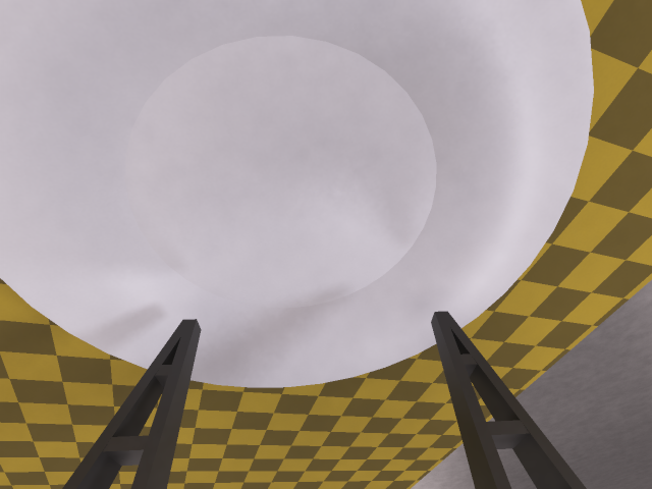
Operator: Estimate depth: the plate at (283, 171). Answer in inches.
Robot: 3.9 inches
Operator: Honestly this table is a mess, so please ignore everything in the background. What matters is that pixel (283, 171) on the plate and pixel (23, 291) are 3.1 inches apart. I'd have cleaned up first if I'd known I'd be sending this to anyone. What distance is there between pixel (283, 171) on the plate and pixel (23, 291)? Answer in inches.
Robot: 3.1 inches
